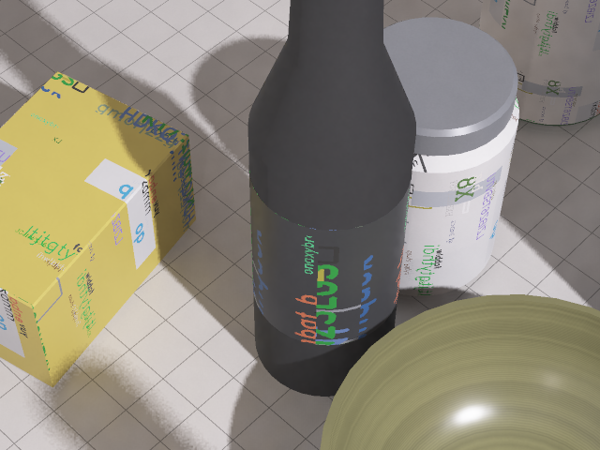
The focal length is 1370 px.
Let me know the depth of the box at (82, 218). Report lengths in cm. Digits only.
55.9

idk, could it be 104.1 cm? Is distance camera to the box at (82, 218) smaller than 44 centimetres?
No.

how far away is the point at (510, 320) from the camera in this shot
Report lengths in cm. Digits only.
55.2

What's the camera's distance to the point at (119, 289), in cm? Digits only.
59.5

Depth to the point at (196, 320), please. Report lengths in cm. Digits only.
60.2

